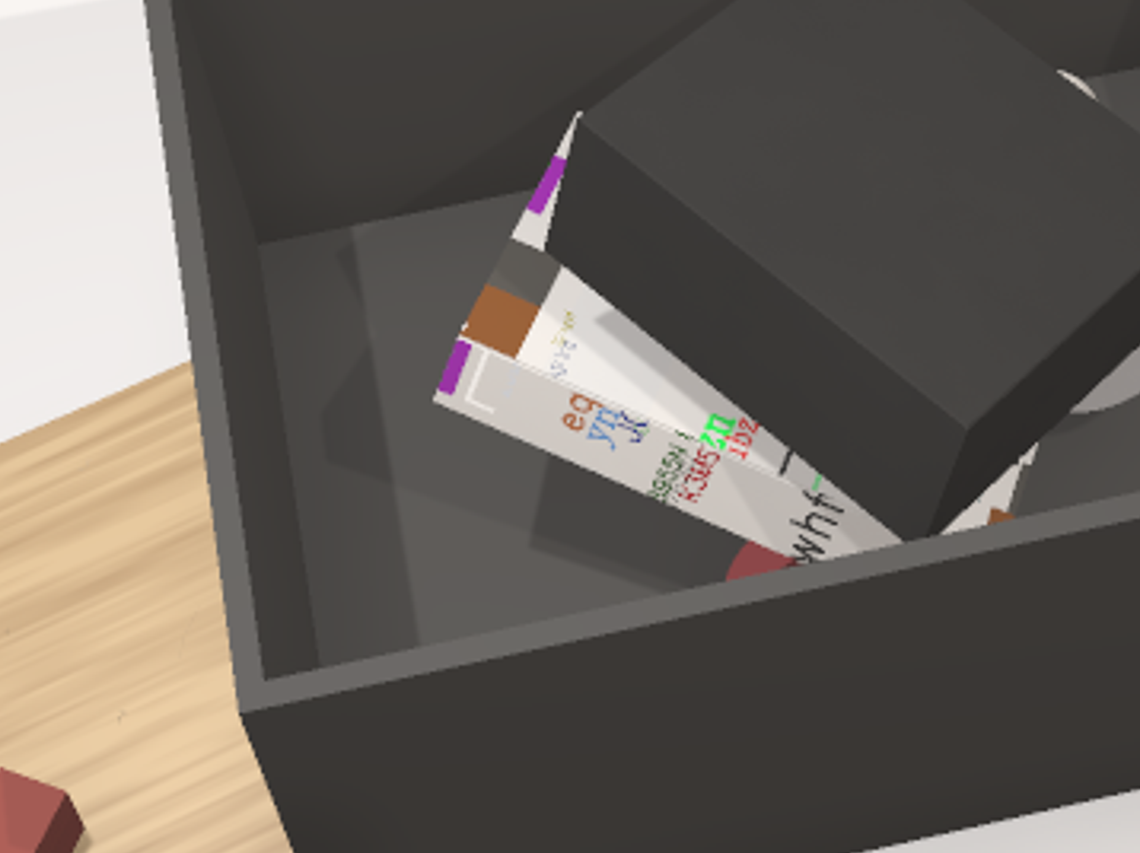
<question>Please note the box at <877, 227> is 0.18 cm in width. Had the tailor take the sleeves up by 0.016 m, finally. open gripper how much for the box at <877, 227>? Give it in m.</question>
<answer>0.18 cm can't be right. It looks like about 0.18 m.</answer>
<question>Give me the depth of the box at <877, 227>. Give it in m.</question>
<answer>1.26 m</answer>
